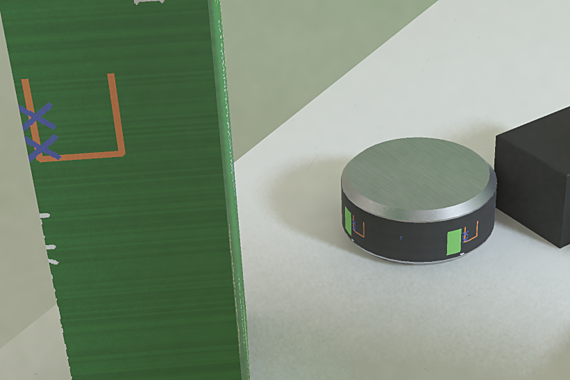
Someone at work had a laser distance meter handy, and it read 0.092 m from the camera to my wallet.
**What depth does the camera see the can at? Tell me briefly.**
About 0.615 m.

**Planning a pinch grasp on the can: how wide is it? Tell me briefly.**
It measures about 0.082 m.

